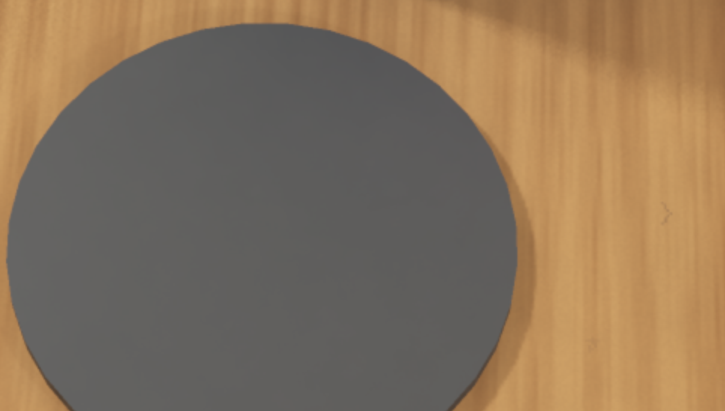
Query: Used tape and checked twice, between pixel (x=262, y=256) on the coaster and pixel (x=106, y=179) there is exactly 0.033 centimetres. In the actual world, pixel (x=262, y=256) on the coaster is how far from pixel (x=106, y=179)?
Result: 0.033 centimetres can't be right. It looks like about 3.5 centimetres.
